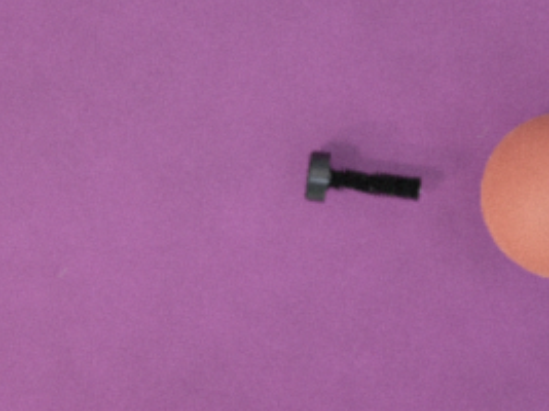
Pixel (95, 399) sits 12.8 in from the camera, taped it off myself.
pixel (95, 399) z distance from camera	12.8 in
